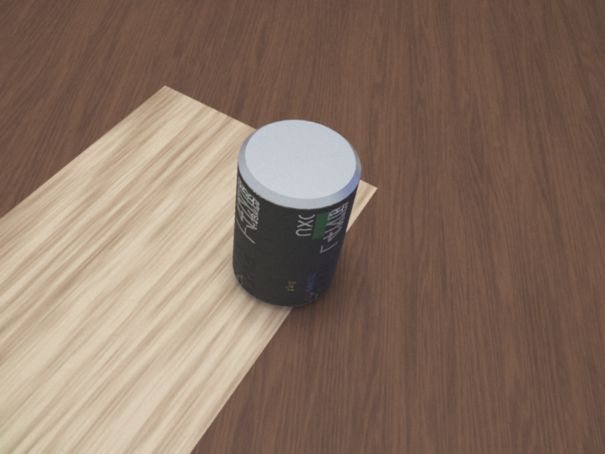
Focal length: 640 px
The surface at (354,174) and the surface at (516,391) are 18.3 cm apart.
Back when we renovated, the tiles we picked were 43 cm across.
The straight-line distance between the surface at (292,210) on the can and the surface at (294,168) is 2.7 cm.
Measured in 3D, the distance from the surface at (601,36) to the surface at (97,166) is 56.1 cm.
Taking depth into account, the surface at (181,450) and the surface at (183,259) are 13.7 cm apart.
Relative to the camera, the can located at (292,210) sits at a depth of 36.2 cm.
